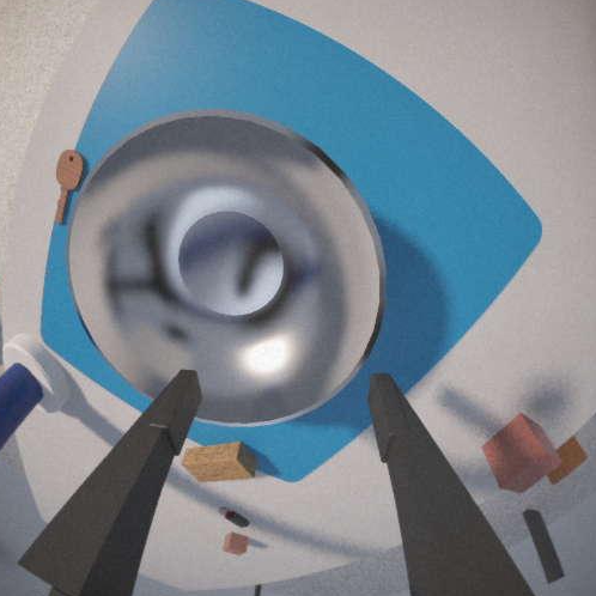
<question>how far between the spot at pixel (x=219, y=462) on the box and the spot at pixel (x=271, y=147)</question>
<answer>237 millimeters</answer>
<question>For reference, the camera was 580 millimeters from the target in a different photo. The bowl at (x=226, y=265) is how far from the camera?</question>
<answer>170 millimeters</answer>
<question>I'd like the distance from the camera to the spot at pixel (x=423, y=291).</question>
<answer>174 millimeters</answer>
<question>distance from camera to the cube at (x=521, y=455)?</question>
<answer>190 millimeters</answer>
